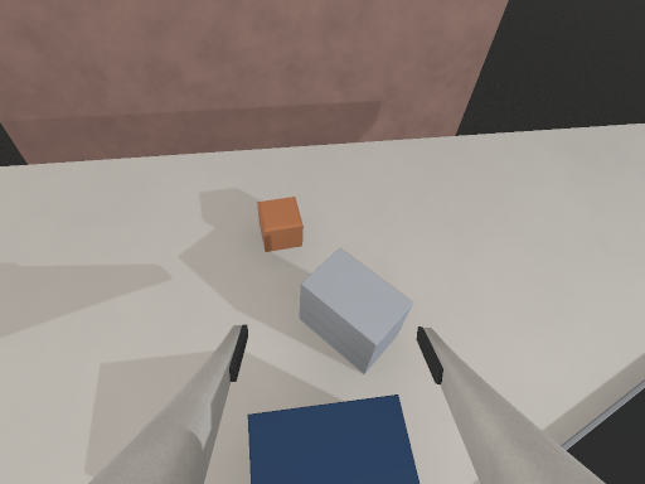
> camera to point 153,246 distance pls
Its depth is about 26.9 cm.
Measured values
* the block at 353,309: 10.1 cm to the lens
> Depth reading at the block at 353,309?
That's 10.1 cm.
